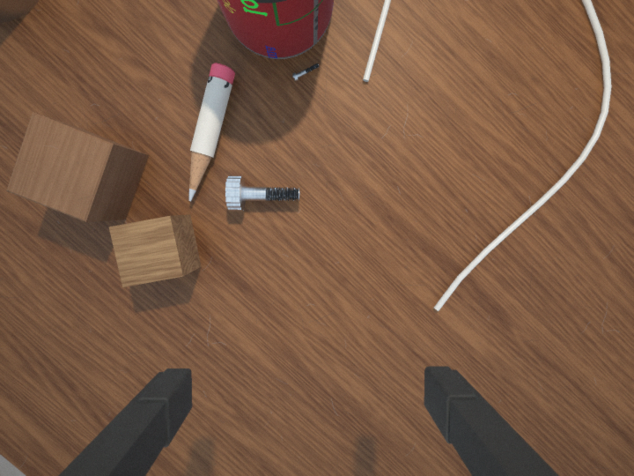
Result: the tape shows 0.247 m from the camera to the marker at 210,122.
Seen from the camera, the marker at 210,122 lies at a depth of 0.247 m.
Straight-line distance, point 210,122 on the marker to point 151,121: 0.048 m.
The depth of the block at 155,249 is 0.231 m.
